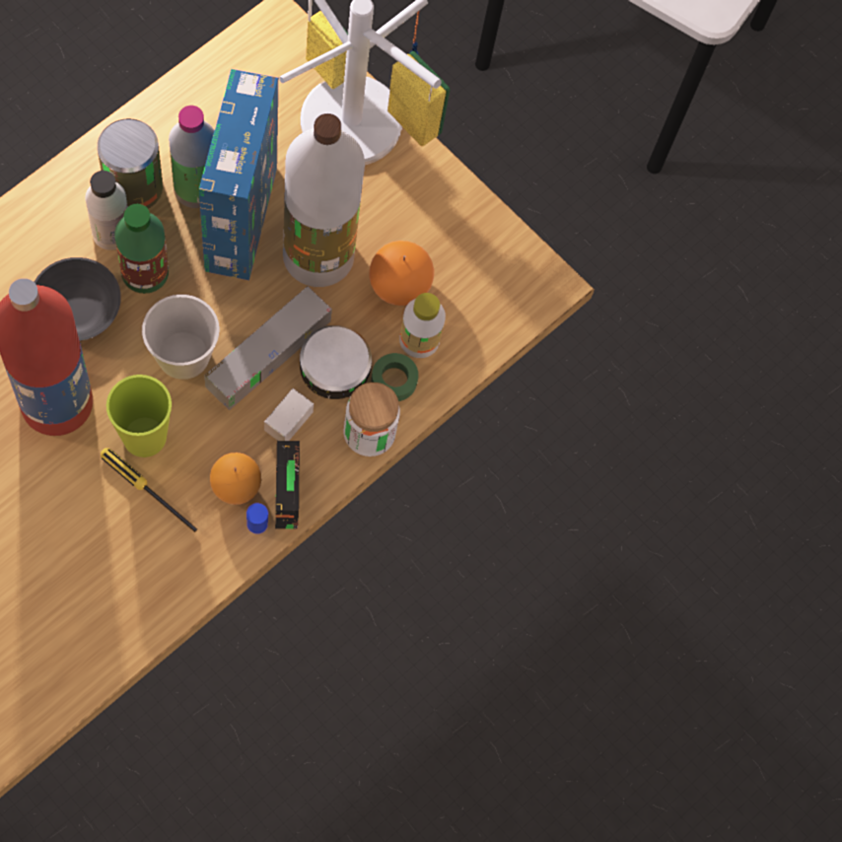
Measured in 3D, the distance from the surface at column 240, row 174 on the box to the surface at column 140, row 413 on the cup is 31 centimetres.
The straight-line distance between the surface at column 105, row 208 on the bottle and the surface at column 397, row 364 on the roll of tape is 39 centimetres.
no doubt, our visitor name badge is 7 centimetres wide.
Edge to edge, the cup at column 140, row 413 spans 7 centimetres.
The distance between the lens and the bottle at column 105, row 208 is 205 centimetres.
